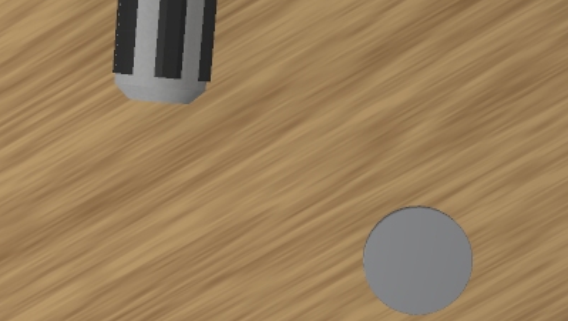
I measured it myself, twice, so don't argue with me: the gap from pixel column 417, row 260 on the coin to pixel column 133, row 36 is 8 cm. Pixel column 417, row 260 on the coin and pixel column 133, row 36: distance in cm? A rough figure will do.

8

